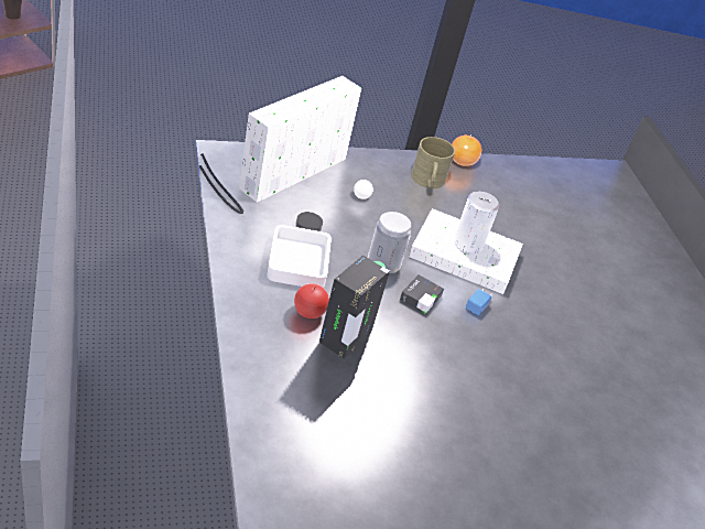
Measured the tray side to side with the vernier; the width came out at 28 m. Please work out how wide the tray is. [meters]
I think there's been a mix-up: it looks like 0.12 m, not 28 m.

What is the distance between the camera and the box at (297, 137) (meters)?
1.94 m

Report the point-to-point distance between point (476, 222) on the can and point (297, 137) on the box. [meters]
0.42 m

